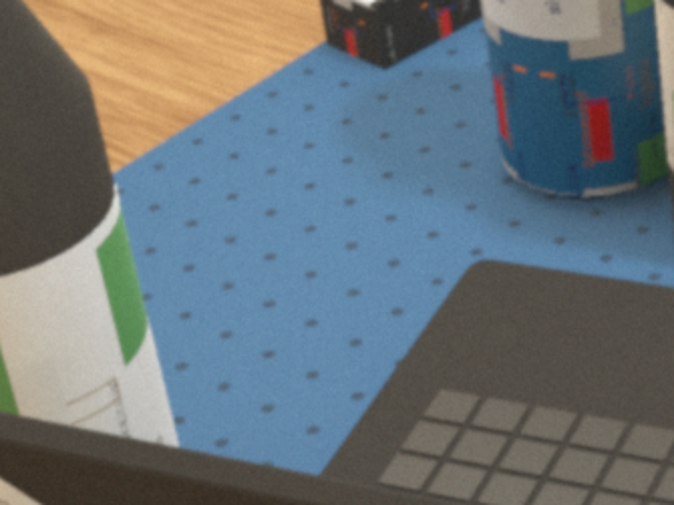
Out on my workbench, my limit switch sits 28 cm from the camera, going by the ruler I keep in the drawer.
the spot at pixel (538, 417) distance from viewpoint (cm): 79
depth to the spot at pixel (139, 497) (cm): 58
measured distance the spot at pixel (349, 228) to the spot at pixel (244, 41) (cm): 169
